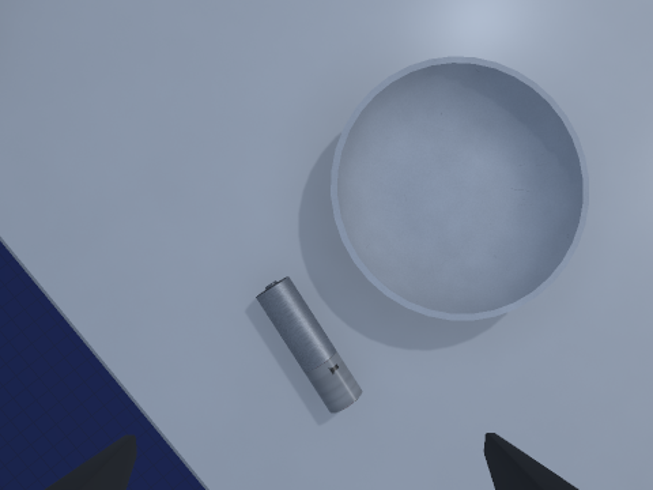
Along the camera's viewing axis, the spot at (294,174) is 278 mm out.
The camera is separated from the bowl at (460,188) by 281 mm.
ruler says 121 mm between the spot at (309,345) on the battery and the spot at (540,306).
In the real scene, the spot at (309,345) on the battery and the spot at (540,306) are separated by 121 mm, point to point.
